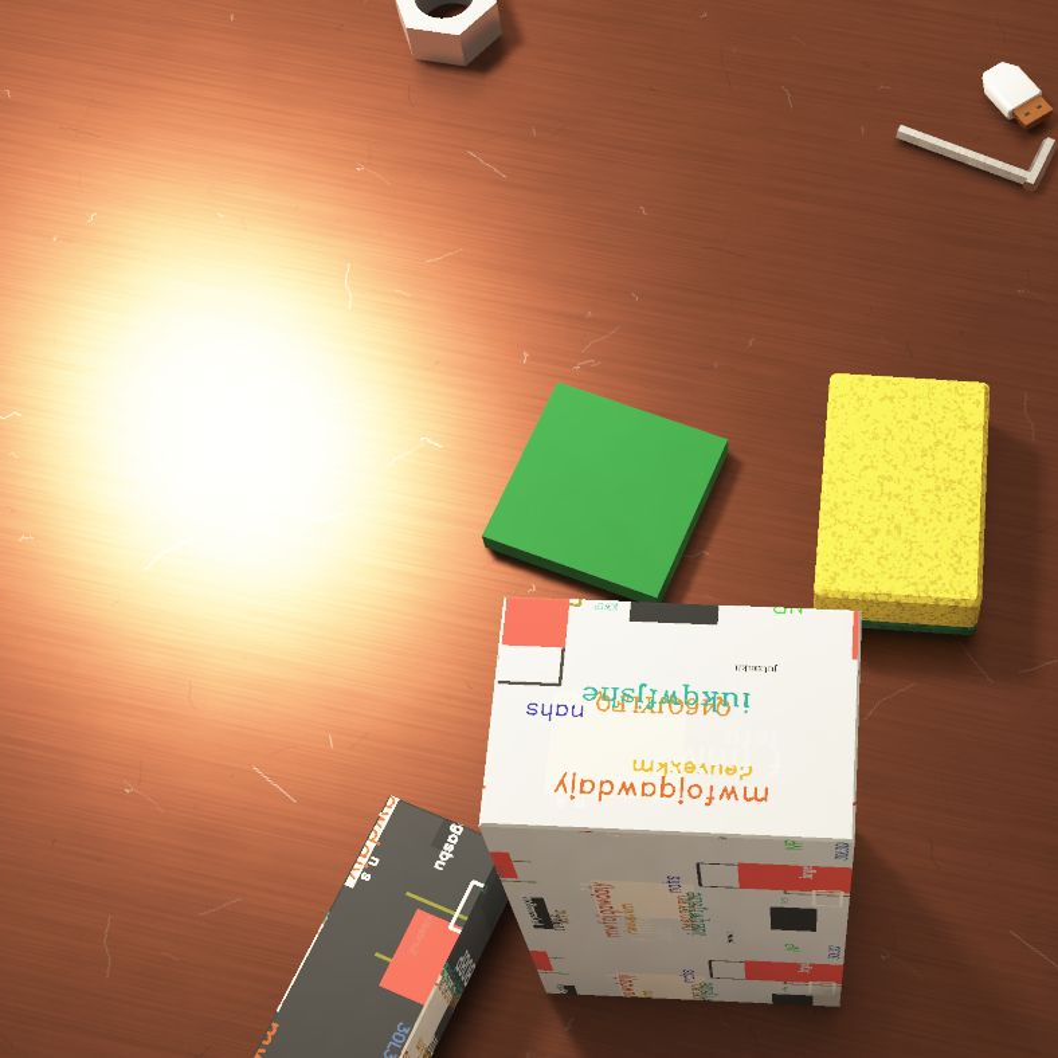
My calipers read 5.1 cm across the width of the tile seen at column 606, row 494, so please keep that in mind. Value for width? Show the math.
Actual size = 5.1 cm (your figure)
Answer: 5.1 cm
